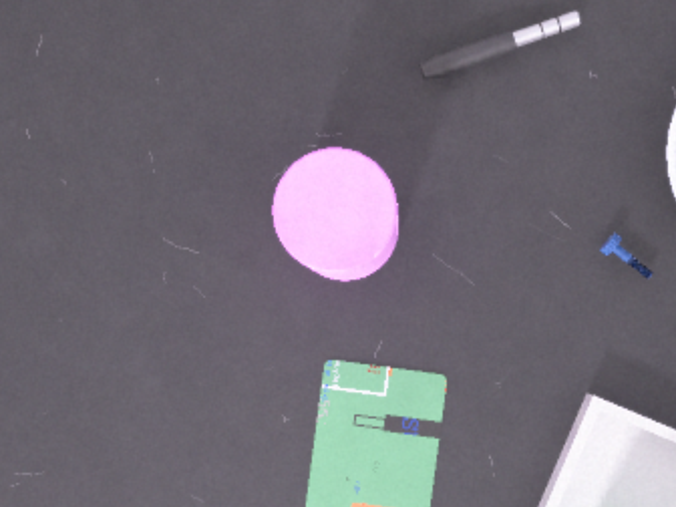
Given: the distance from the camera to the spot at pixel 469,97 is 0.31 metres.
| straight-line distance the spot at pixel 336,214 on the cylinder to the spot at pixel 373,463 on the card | 0.1 metres |
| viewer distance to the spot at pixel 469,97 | 0.31 metres |
